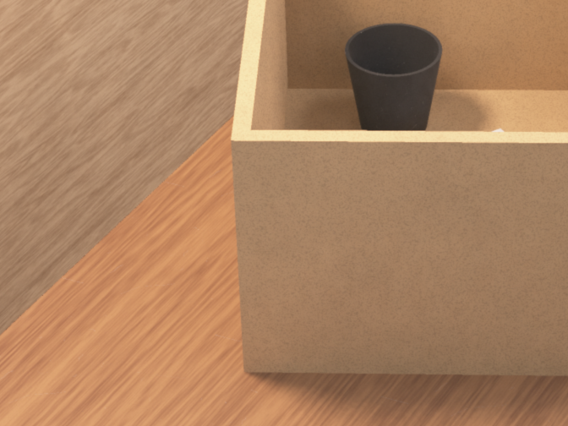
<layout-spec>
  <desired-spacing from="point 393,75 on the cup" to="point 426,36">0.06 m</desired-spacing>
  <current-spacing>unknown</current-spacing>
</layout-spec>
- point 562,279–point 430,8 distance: 0.4 m.
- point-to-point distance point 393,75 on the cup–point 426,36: 0.07 m.
